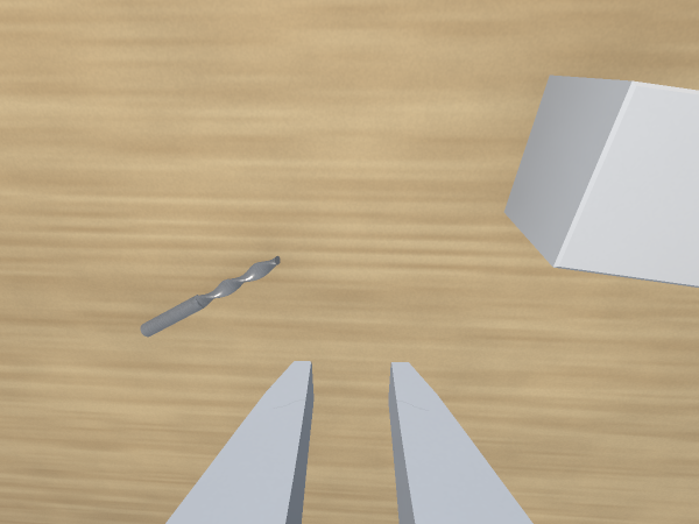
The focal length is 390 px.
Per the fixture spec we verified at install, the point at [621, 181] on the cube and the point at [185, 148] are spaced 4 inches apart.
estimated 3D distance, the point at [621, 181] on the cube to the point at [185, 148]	4 inches
